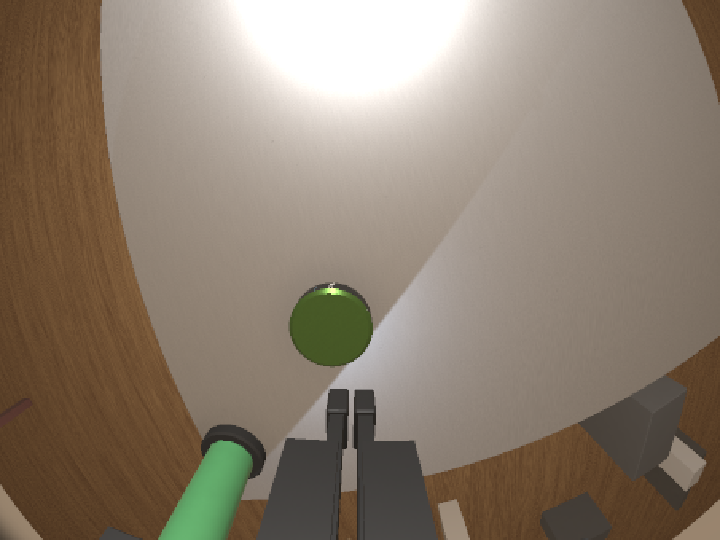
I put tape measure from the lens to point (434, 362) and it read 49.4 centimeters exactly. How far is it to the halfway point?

24.7 centimeters

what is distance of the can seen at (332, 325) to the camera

43.3 centimeters

